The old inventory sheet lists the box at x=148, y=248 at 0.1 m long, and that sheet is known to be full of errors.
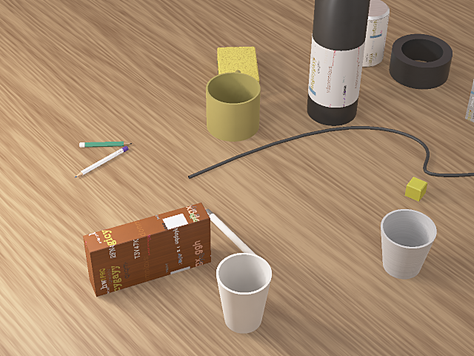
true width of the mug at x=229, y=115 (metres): 0.1
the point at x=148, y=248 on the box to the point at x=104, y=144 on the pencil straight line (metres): 0.3
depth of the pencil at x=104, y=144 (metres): 1.5
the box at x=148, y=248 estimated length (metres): 0.2
